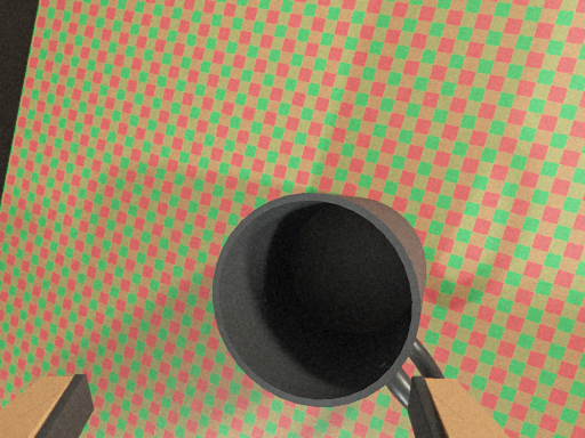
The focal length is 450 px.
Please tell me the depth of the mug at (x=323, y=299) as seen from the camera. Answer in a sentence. The camera sees the mug at (x=323, y=299) at a depth of 27.3 cm.
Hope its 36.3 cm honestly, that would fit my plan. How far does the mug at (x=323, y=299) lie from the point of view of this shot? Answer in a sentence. The distance between the lens and the mug at (x=323, y=299) is 27.3 cm.
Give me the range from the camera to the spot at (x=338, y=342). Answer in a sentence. Measured from the camera, the spot at (x=338, y=342) is 24.9 cm away.
